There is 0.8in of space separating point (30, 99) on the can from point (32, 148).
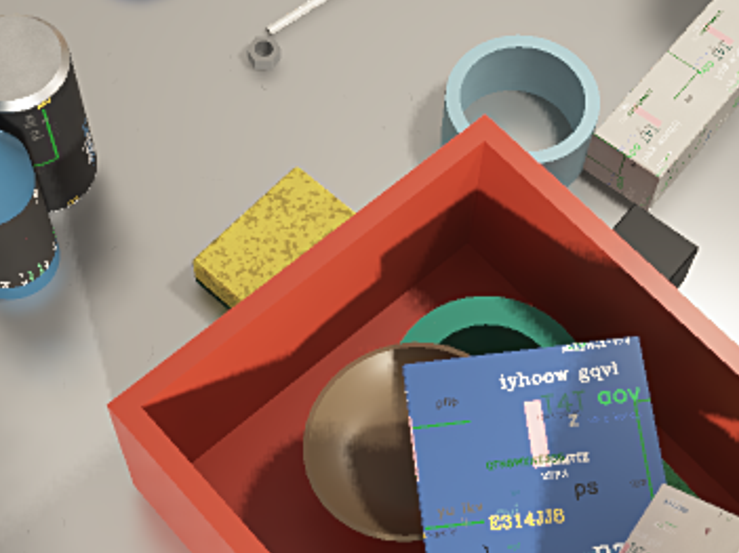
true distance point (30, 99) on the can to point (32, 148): 0.8in
